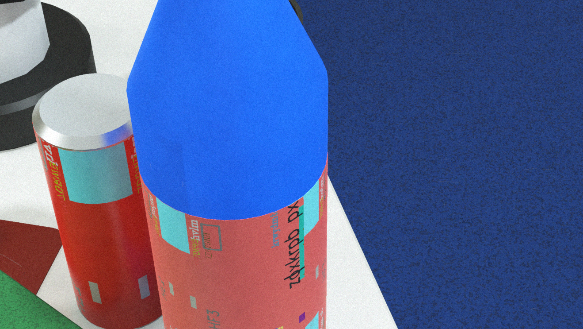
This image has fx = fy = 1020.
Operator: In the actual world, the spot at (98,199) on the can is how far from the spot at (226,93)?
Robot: around 136 mm
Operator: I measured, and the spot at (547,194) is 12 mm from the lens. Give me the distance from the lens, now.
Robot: About 1854 mm, going by the photo. Is 12 mm a typo?
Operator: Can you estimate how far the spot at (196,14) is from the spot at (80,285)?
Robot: around 215 mm
